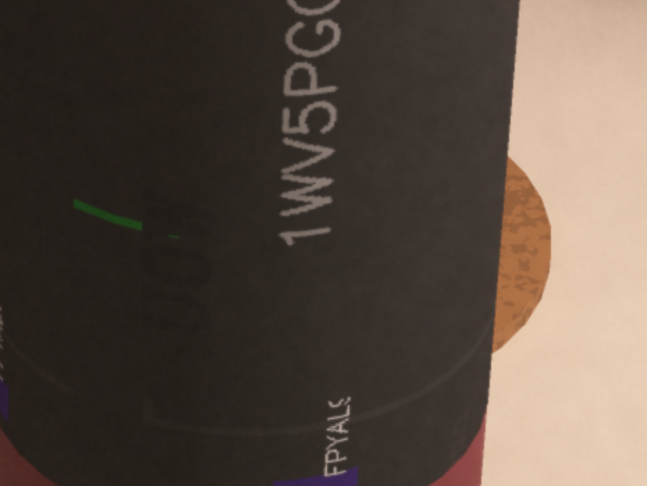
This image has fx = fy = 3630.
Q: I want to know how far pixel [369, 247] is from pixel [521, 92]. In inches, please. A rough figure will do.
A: approximately 8 in
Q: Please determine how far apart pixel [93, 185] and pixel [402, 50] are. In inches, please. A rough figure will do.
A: approximately 2 in
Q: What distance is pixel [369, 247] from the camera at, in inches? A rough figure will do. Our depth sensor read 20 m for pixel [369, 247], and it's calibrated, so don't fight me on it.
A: About 20 in, going by the photo. Is 20 m a typo?
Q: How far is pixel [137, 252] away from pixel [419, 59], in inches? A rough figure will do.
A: approximately 2 in
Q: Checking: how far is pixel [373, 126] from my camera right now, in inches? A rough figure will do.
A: approximately 19 in
